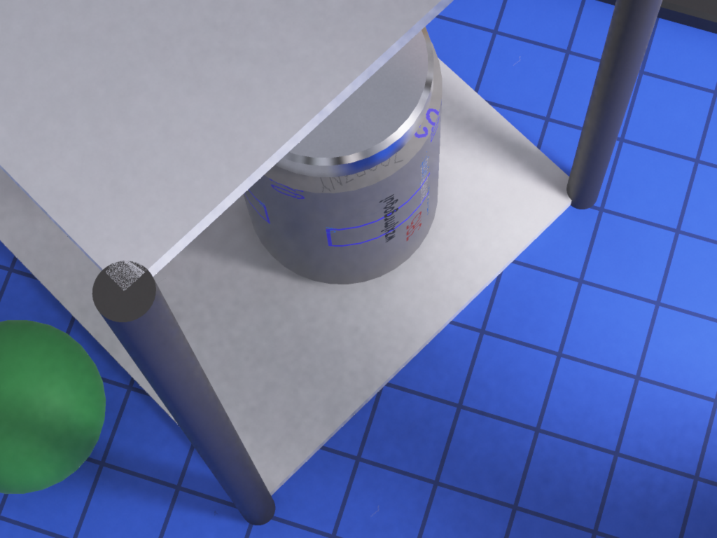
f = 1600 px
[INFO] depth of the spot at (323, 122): 20.8 inches
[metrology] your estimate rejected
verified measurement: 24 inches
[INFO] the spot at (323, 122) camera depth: 24 inches
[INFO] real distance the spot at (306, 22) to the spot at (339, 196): 8.7 inches
